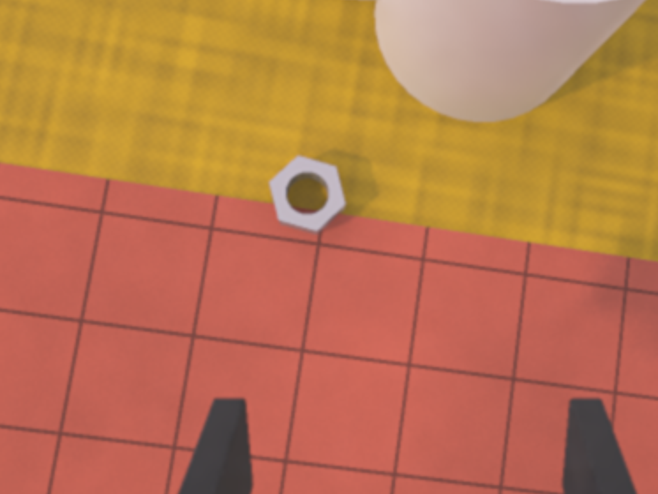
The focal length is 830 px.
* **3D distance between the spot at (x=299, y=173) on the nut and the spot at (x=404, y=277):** 4.4 cm
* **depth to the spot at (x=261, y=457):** 24 cm
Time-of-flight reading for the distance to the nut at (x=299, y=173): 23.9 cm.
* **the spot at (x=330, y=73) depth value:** 25.3 cm
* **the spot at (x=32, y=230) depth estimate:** 24.6 cm
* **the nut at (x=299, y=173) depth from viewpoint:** 23.9 cm
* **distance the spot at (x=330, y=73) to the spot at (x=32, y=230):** 9.7 cm
